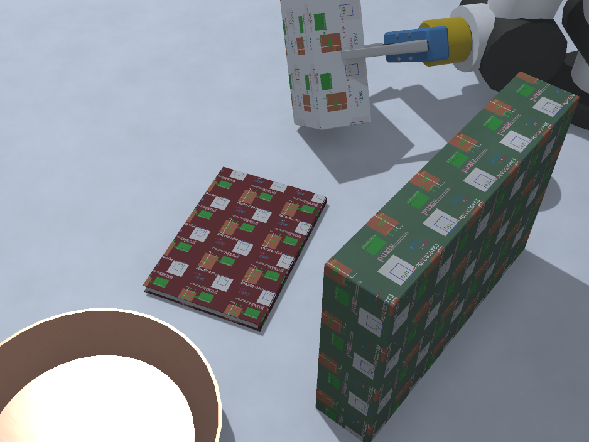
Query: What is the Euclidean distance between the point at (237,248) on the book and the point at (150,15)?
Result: They're about 502 millimeters apart.
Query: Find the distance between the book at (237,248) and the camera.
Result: Roughly 815 millimeters from the viewpoint.
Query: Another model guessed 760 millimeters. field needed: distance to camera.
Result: It's 815 millimeters away.
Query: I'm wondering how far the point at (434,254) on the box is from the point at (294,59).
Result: I'd say 440 millimeters.
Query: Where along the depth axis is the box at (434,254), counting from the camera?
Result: 548 millimeters.
